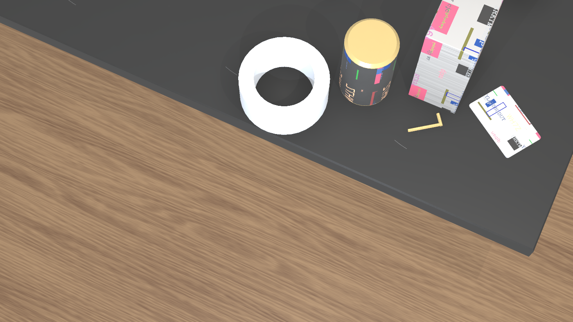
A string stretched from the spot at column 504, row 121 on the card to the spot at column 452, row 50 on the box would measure 0.185 metres.
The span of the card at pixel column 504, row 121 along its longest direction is 0.085 metres.
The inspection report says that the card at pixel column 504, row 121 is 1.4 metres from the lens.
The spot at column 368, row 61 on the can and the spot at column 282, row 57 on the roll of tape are 0.159 metres apart.
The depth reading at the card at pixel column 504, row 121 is 1.4 metres.
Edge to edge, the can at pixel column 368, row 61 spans 0.069 metres.
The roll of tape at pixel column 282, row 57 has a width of 0.121 metres.
